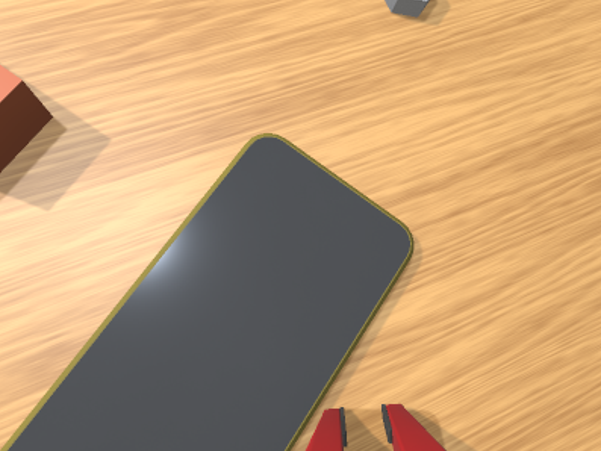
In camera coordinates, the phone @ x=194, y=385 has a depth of 14.8 cm.
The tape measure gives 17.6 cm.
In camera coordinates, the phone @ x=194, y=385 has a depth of 17.6 cm.
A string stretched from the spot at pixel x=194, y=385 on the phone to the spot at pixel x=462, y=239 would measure 12.5 cm.
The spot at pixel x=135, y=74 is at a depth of 20.9 cm.
